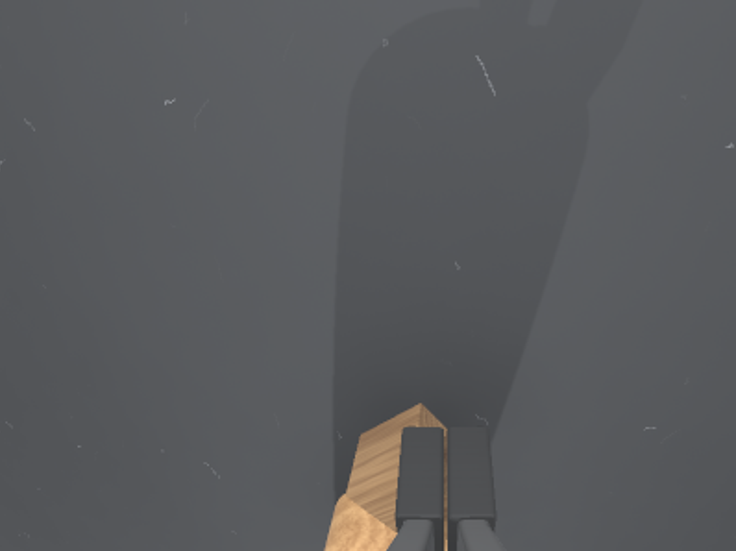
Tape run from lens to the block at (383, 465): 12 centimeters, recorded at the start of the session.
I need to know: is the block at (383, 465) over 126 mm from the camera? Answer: No.
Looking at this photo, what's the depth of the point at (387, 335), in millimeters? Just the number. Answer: 123
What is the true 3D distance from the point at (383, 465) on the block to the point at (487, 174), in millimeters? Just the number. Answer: 77
